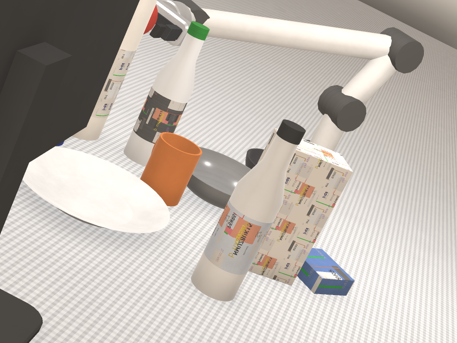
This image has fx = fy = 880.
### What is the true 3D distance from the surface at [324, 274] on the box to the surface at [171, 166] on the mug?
26.2 cm.

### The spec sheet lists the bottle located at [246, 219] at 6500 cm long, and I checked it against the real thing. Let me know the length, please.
6500 cm can't be right. It looks like about 23.6 cm.

